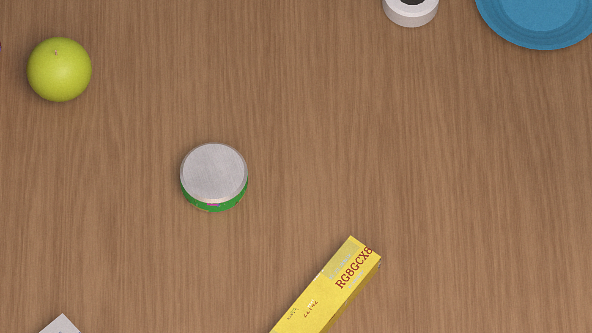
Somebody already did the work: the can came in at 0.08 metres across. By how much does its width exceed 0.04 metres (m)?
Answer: 0.04 metres
